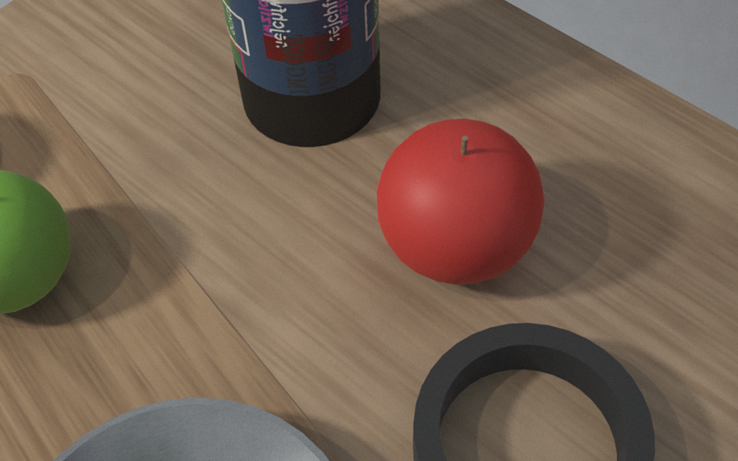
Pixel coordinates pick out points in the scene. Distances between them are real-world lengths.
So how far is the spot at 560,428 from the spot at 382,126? A straight line from the spot at 560,428 to the spot at 382,126 would be 18.8 centimetres long.
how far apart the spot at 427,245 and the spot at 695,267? From the spot at 427,245 to the spot at 695,267 it is 13.9 centimetres.
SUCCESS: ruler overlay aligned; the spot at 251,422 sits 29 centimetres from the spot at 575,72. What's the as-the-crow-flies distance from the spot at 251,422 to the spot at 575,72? The segment joining the spot at 251,422 and the spot at 575,72 has a length of 29 centimetres.
